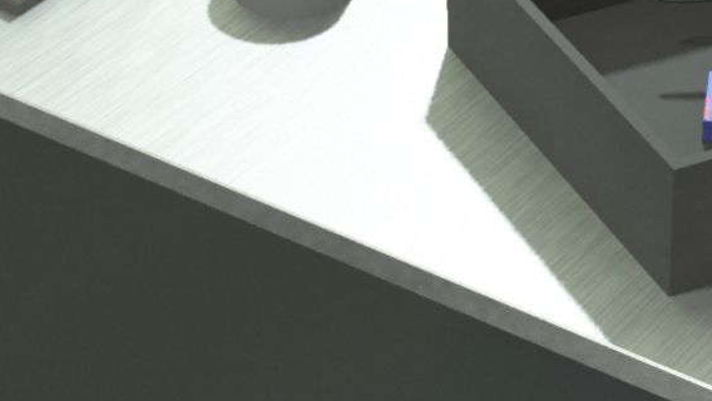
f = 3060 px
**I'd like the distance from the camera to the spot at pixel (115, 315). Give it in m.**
3.84 m

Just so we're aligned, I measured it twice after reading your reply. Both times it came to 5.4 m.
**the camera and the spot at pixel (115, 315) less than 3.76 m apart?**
No

